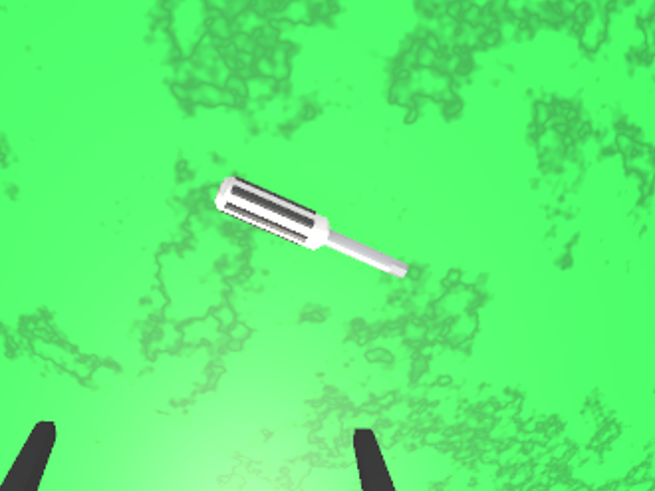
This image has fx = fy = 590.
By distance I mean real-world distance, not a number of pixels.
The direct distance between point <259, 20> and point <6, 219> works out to 17.6 cm.
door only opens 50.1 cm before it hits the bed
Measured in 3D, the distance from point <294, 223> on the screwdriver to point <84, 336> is 14.8 cm.
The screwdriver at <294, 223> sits 29.6 cm from the camera.
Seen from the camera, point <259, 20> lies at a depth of 27.2 cm.
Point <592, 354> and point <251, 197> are 25.5 cm apart.
